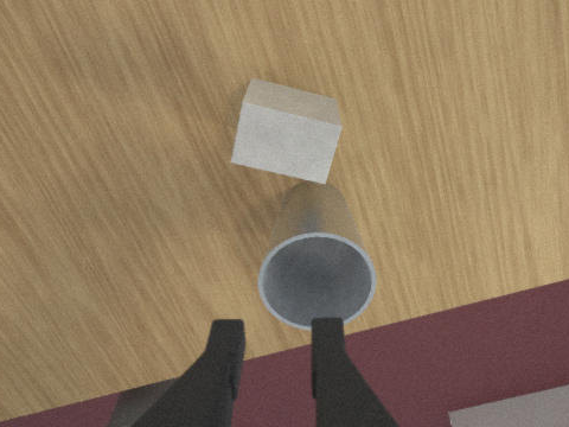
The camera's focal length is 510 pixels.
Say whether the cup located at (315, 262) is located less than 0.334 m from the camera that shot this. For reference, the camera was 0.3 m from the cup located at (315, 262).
yes
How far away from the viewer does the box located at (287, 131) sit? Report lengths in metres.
0.241 m
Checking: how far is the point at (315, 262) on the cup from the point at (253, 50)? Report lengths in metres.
0.124 m
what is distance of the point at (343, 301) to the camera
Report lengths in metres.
0.266 m
